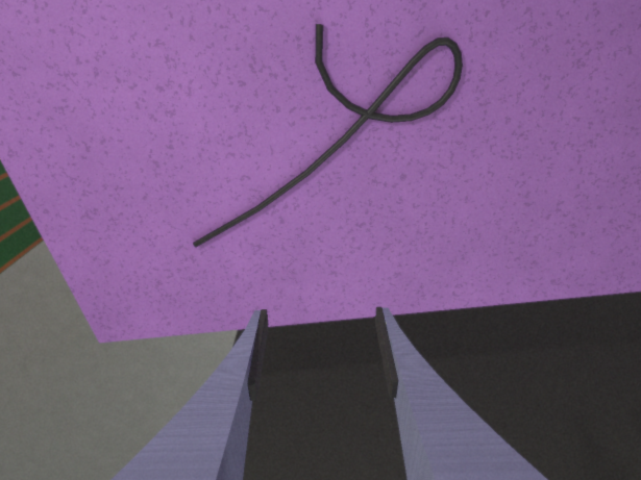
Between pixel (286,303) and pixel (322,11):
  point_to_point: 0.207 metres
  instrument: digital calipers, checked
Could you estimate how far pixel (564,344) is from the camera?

0.633 metres

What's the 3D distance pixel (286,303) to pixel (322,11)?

0.207 metres

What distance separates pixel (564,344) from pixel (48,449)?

1.671 metres

